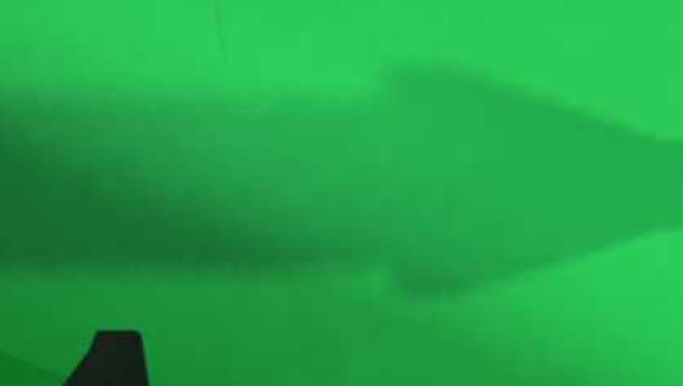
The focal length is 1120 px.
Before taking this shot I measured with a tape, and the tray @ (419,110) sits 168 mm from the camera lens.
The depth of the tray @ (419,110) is 168 mm.
